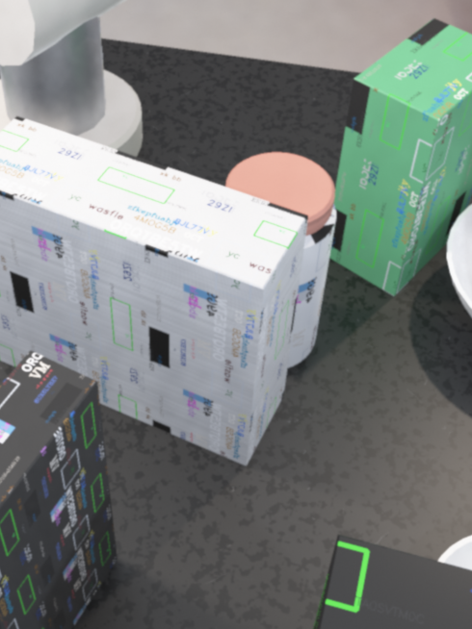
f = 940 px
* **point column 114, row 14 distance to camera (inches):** 91.9
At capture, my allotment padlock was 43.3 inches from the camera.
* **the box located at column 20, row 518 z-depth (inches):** 15.7
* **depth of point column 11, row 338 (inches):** 24.1
